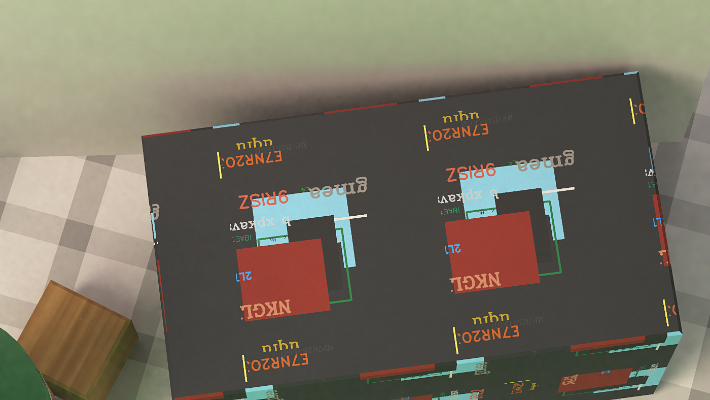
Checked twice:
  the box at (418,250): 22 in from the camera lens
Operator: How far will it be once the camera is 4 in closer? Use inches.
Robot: 18 in
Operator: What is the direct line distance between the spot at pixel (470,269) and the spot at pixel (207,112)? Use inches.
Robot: 3.1 in
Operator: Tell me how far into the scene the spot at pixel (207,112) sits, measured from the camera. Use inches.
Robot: 23.7 in
